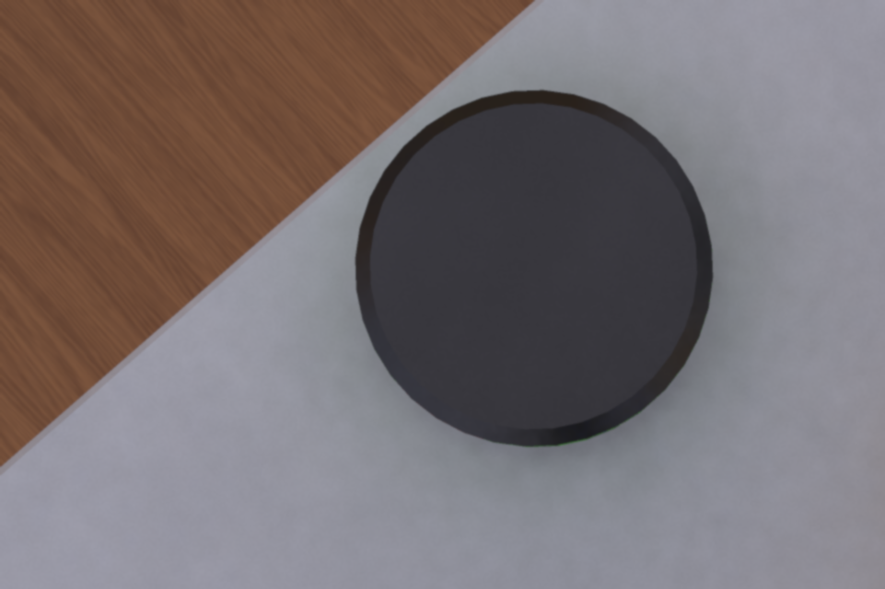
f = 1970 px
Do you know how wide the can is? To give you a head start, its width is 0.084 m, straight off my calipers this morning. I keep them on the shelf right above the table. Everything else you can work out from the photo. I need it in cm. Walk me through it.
Physical size ≈ 8.4 cm, as given
Answer: 8.4 cm
